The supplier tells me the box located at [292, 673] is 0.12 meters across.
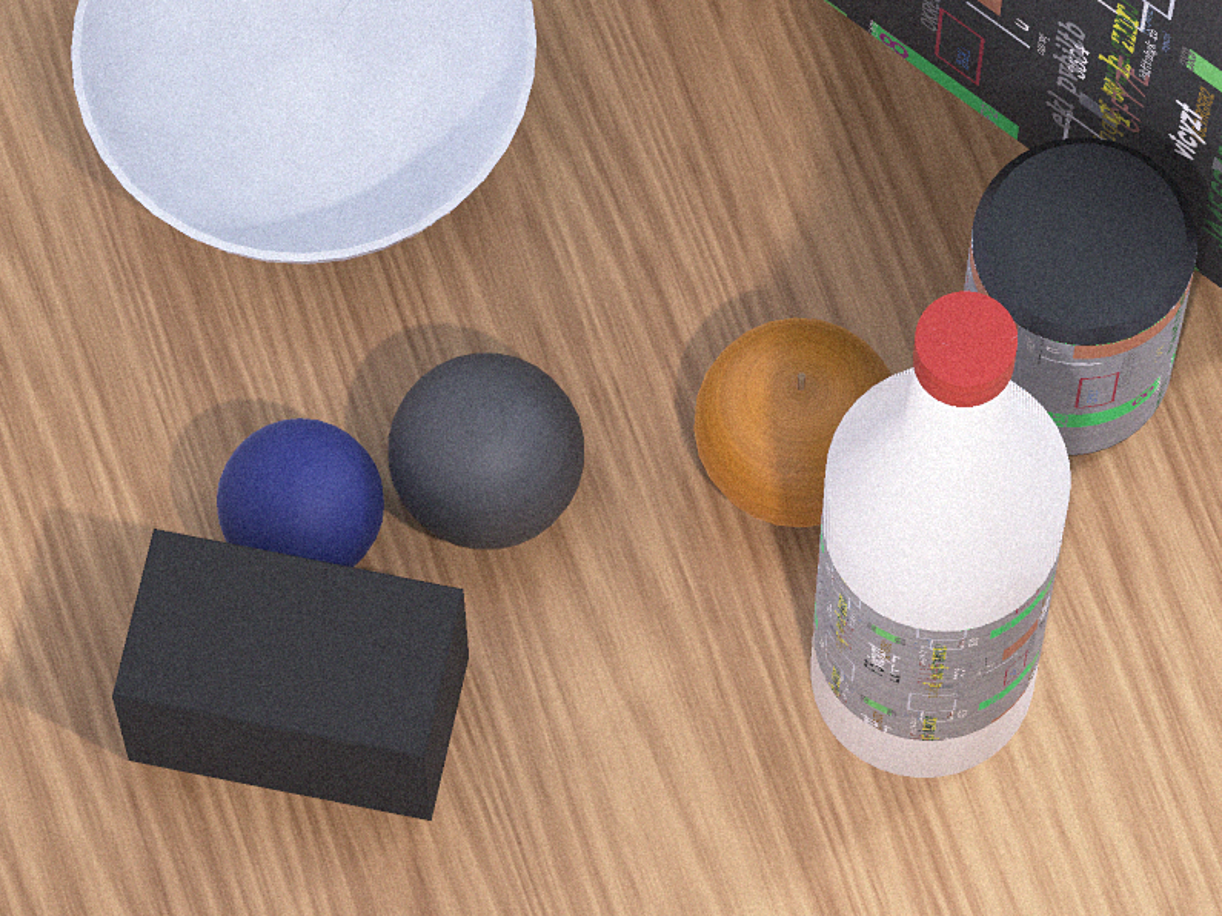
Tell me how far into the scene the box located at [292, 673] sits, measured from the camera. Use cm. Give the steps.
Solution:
Physical size = 12.0 cm (your figure)
Edge pixels: (126, 641), (457, 707)
Size in pixels = √((457 − 126)² + (707 − 641)²) = 338 px
Focal length ≈ 6060 px
Distance from the camera = focal length × physical size ÷ size in pixels = 6060 × 12.0 ÷ 338 = 215.1 cm
